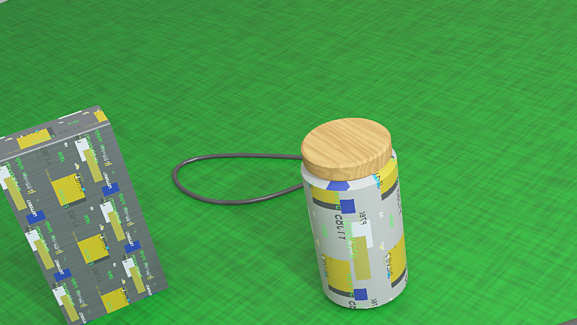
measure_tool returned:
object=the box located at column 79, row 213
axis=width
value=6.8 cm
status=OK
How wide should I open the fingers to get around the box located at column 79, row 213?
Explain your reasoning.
Physical span = 6.8 cm (from the question)
Answer: 6.8 cm
